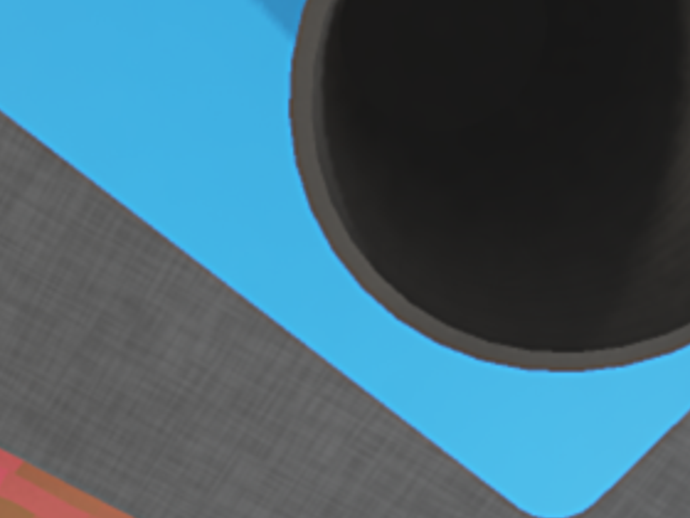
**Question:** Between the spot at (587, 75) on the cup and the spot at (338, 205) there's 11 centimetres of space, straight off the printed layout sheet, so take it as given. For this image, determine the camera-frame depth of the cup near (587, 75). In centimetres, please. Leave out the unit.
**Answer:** 24.5

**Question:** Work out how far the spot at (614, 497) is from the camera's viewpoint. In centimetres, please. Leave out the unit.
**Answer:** 32.3

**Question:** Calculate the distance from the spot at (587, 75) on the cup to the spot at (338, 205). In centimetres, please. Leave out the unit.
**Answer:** 11

